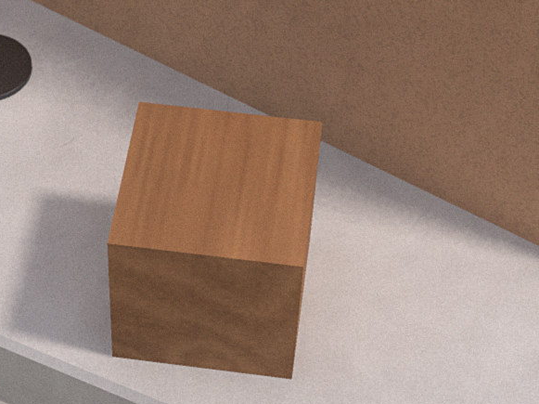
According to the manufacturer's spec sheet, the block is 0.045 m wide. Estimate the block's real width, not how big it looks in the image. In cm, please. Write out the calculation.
True span = 4.5 cm (given)
No estimate is needed, so the answer is 4.5 cm.
